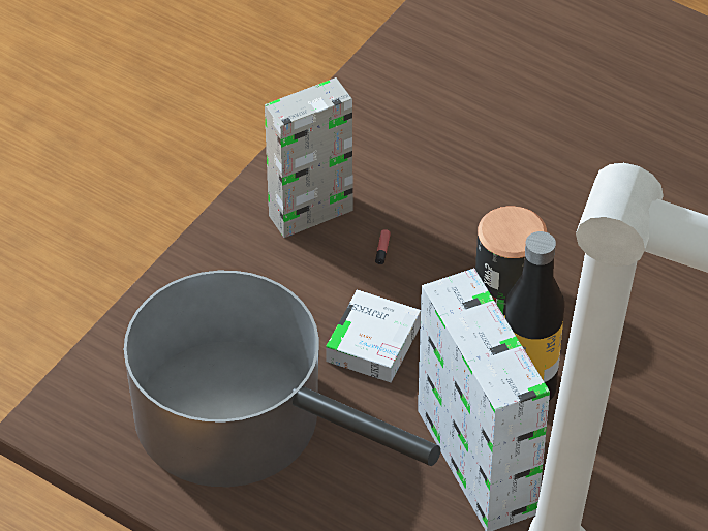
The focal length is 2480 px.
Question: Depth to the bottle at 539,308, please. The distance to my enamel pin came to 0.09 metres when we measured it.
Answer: Roughly 2.51 metres.

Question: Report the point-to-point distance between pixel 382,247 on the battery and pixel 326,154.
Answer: About 0.13 metres apart.

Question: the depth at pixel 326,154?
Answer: Around 2.72 metres.

